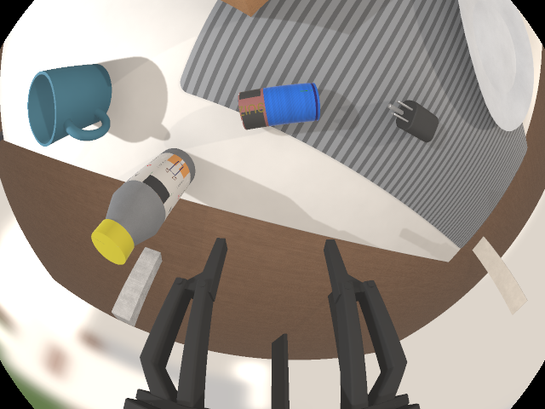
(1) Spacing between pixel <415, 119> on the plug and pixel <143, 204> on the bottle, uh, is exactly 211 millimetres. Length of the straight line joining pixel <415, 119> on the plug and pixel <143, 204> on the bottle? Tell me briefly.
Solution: Straight line: 211 millimetres.
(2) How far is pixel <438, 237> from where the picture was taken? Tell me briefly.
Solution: 234 millimetres from the camera.
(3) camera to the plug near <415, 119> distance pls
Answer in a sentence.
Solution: It's 120 millimetres away.
